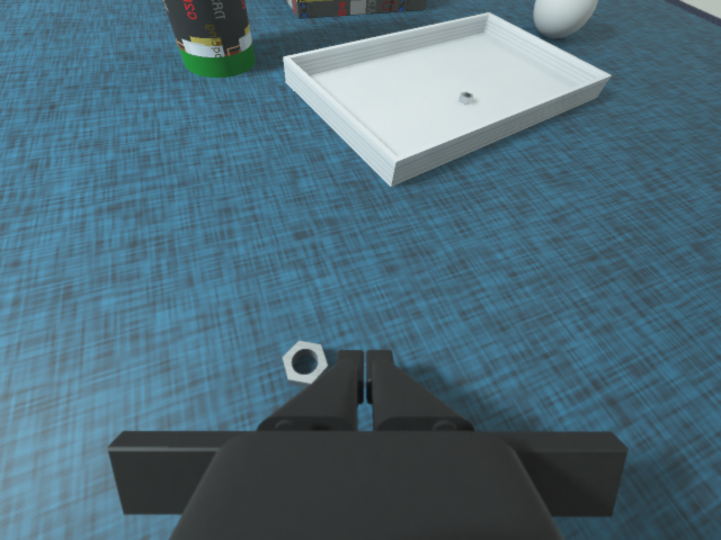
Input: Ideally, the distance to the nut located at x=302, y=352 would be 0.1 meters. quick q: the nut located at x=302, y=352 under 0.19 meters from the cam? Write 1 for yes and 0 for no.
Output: 1
